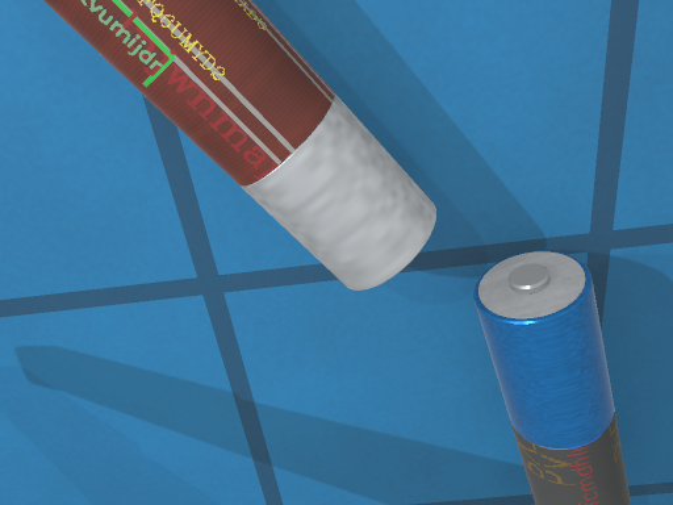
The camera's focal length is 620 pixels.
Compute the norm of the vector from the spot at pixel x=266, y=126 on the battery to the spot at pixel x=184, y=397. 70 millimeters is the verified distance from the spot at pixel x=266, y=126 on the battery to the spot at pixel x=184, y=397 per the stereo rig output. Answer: 70 millimeters.
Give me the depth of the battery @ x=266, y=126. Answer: 77 millimeters.
